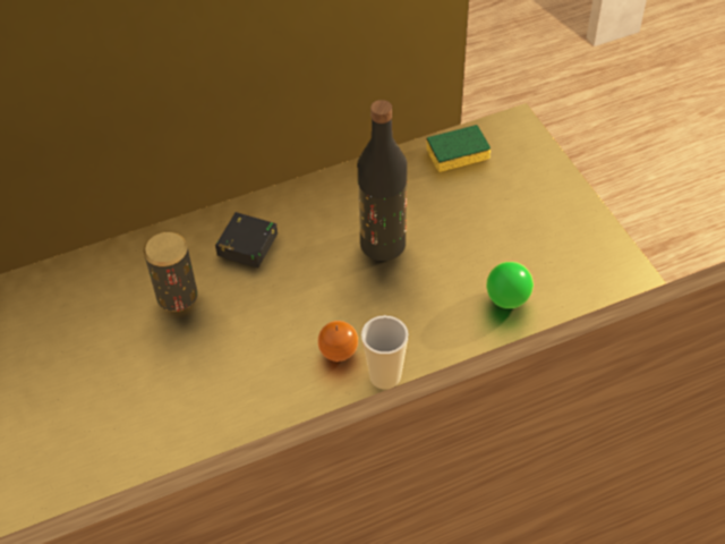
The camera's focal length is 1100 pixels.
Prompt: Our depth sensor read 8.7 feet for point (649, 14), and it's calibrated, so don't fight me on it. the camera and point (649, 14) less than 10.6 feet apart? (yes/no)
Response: Yes.

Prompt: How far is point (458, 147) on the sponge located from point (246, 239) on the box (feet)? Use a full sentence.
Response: The direct distance between point (458, 147) on the sponge and point (246, 239) on the box works out to 1.1 feet.

